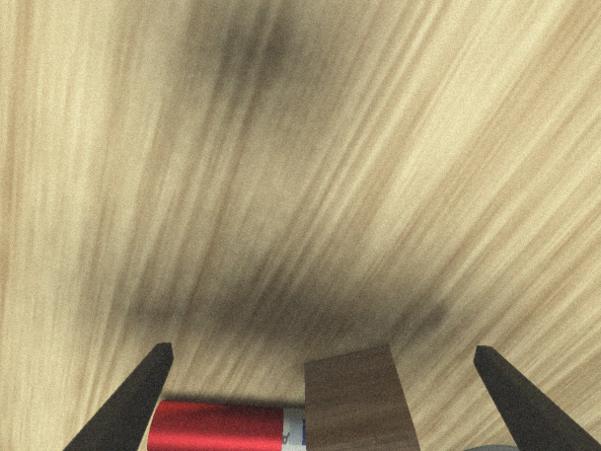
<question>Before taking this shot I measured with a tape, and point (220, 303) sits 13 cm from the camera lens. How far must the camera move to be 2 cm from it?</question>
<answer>That would be 11 cm.</answer>
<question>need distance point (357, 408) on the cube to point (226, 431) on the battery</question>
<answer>I get 6.1 cm.</answer>
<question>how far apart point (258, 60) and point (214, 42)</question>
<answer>I get 1.2 cm.</answer>
